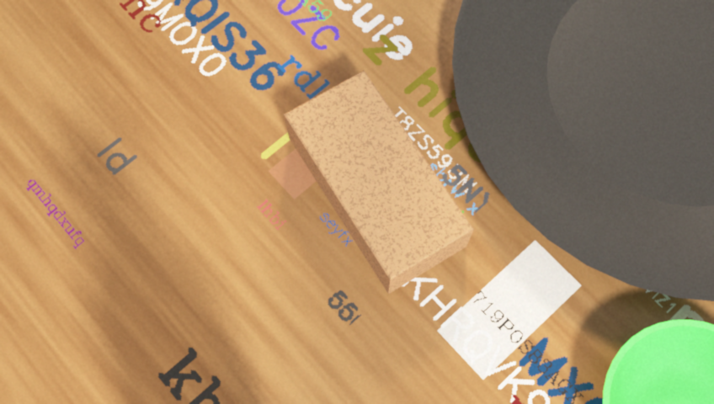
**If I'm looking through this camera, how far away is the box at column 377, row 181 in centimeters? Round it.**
40 cm

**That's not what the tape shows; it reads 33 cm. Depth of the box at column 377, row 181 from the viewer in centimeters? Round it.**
33 cm

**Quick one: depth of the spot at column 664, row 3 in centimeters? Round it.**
38 cm

